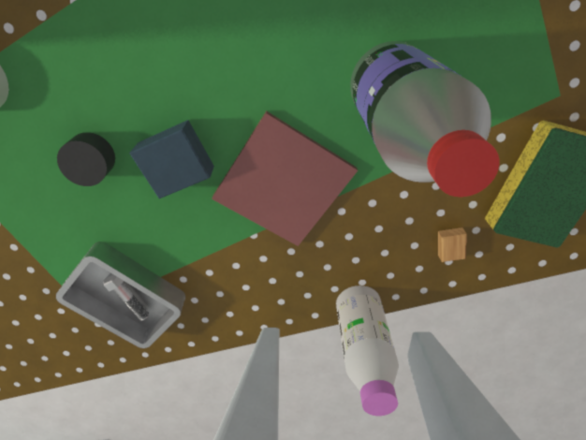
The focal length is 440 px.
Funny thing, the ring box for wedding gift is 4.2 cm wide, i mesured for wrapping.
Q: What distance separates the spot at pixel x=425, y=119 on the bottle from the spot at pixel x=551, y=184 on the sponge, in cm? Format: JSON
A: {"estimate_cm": 22}
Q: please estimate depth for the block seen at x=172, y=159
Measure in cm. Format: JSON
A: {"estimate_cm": 36.7}
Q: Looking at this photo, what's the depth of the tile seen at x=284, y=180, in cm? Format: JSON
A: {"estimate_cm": 40}
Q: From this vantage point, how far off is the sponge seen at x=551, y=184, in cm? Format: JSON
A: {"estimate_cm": 38.6}
